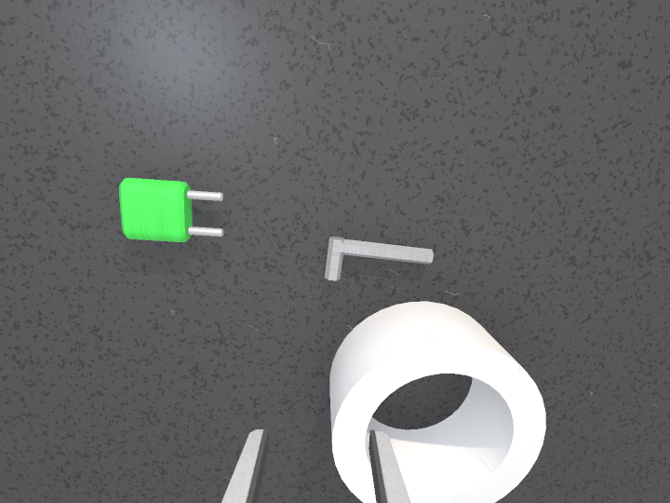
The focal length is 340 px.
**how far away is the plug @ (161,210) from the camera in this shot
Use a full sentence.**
The distance between the lens and the plug @ (161,210) is 6.7 inches.

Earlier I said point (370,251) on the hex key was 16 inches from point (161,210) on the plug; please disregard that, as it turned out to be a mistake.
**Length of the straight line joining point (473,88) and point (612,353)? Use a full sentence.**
The vector from point (473,88) to point (612,353) has a length of 7.5 inches.

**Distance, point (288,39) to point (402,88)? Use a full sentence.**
The Euclidean distance from point (288,39) to point (402,88) measures 2.4 inches.

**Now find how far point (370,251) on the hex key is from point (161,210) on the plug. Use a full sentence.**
The distance from point (161,210) on the plug to point (370,251) on the hex key is 4.3 inches.

